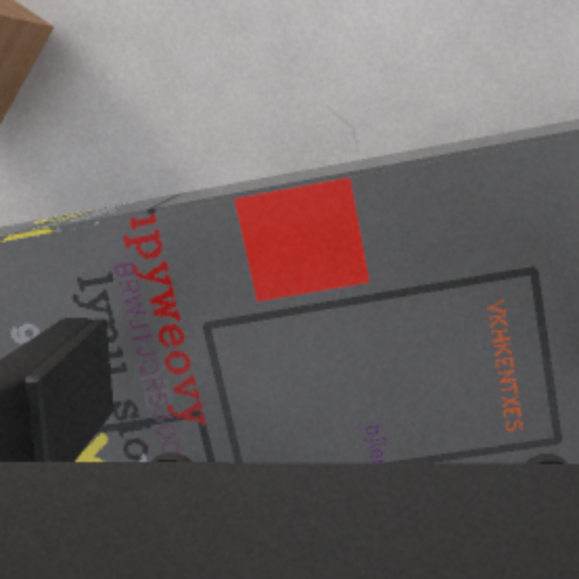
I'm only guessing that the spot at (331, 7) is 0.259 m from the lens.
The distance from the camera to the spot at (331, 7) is 0.14 m.
